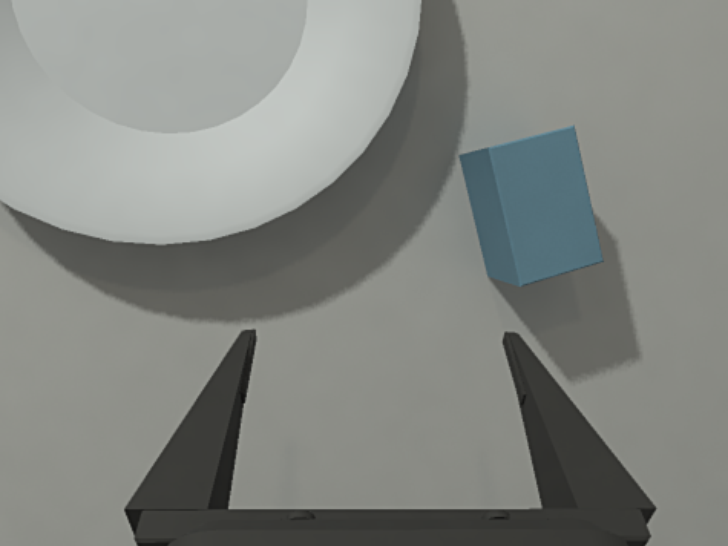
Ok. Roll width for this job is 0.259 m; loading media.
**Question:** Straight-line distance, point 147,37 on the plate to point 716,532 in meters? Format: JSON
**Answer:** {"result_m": 0.315}

